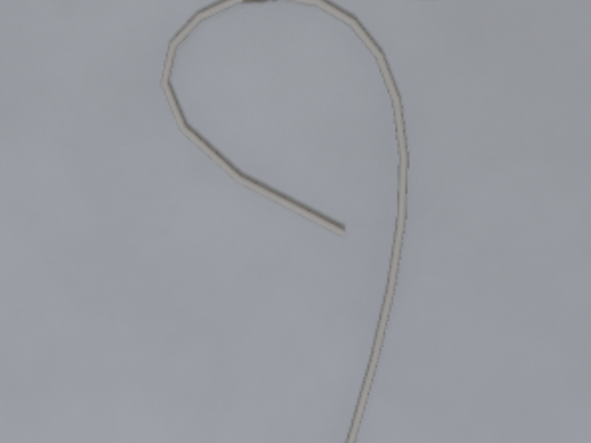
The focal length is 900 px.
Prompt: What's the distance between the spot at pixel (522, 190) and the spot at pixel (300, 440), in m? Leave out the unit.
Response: 0.123

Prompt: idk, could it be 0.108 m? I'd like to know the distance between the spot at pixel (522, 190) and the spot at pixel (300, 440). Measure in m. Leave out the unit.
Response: 0.123

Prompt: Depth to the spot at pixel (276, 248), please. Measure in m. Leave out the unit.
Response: 0.331

